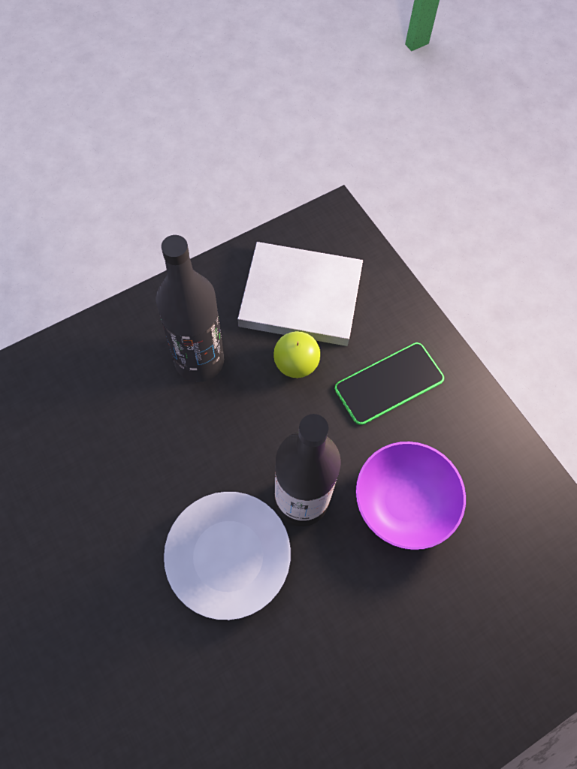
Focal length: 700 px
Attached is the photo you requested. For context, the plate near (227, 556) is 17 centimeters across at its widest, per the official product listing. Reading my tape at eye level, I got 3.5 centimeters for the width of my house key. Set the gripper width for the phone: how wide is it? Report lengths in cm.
7.4 centimeters.
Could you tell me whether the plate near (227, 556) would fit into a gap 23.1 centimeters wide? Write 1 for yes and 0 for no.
1
